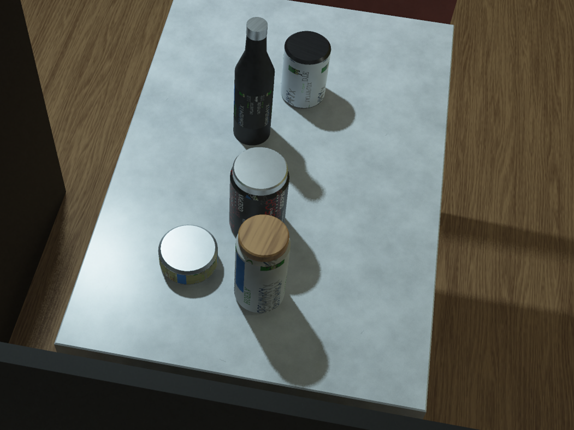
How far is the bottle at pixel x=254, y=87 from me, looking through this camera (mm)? 1293 mm
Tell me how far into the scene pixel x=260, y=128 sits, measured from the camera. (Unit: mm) 1374 mm
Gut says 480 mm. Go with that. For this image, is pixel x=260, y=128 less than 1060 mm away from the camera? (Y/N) N
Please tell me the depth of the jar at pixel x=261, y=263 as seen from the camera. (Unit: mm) 1124 mm
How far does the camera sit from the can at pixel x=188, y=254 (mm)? 1238 mm
